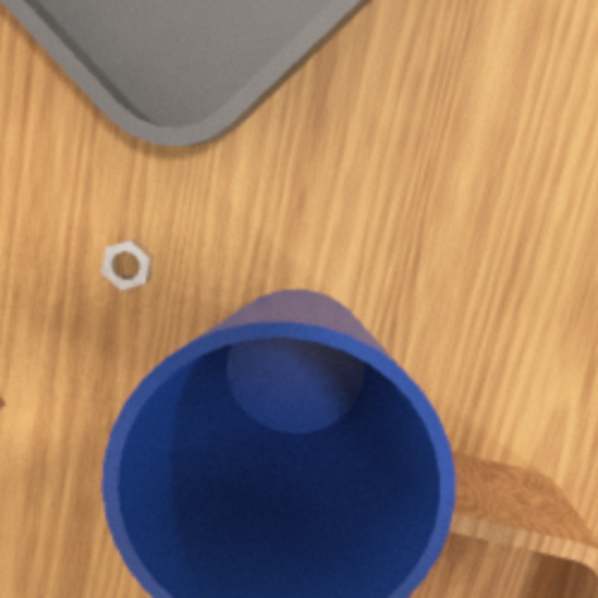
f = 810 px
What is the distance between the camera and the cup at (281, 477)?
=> 22.4 centimetres
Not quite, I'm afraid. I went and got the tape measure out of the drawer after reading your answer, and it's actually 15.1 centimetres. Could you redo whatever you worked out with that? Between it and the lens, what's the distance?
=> 15.1 centimetres
